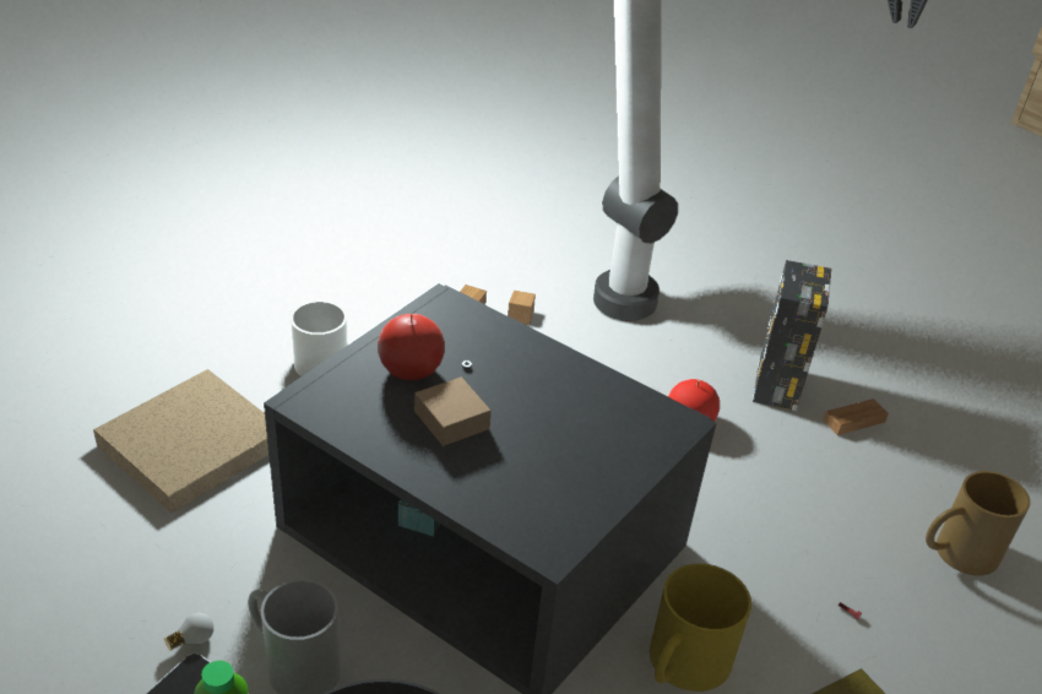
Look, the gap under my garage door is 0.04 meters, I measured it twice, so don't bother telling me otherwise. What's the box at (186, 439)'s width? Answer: Looks like 0.18 meters.
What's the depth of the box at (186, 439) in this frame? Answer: 1.49 meters or so.
